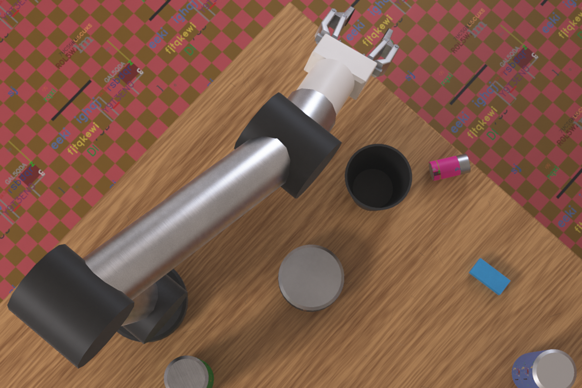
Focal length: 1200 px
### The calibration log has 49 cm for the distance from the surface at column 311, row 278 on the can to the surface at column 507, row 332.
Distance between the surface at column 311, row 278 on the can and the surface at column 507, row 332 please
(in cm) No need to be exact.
49 cm

